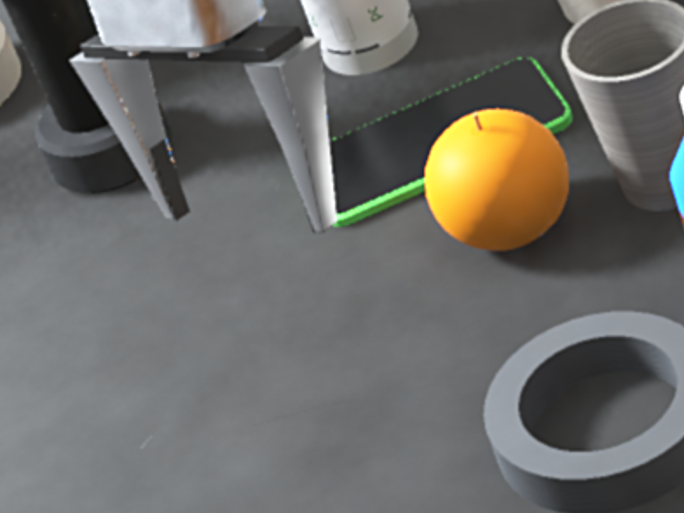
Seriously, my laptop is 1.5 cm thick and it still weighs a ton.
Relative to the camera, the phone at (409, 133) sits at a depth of 149 cm.
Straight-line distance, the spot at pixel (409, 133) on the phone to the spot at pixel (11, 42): 30 cm.
